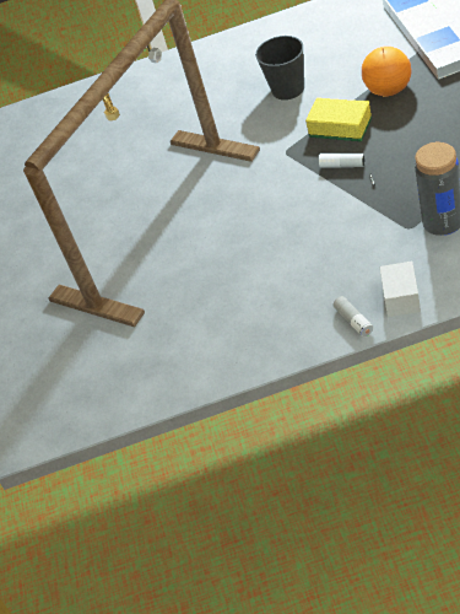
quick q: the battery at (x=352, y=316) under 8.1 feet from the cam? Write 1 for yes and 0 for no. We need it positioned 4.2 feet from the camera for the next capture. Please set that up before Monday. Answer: 1.
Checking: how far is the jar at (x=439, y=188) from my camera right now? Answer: Looks like 5.2 feet.
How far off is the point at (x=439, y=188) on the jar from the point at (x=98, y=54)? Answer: 7.9 feet
